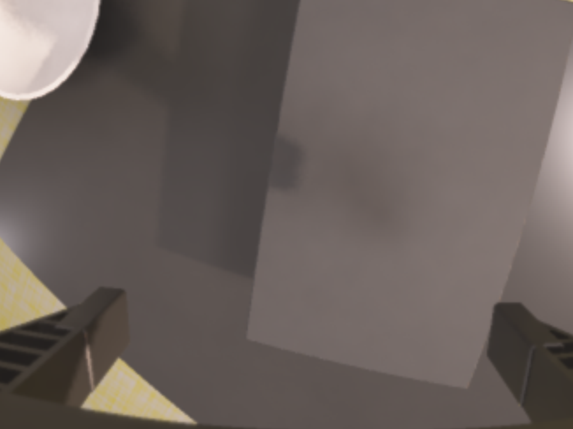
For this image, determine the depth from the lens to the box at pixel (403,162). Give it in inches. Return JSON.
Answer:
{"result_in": 8}
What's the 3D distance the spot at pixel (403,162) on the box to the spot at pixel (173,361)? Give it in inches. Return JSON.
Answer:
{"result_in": 8.5}
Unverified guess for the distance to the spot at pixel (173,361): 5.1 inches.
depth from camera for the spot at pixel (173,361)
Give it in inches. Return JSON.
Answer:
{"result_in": 13.3}
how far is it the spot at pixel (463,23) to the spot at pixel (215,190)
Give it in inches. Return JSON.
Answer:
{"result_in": 6.4}
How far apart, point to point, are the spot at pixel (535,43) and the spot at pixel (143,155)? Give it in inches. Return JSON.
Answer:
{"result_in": 8.4}
